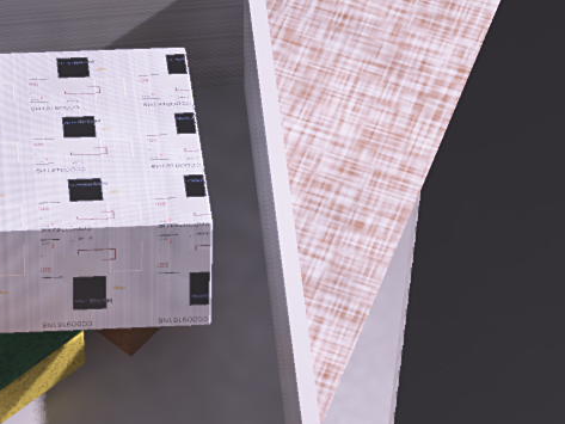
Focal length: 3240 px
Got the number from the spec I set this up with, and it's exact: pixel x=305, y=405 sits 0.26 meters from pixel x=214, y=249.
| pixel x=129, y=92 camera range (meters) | 2.04 |
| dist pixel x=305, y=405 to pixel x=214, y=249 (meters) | 0.26 |
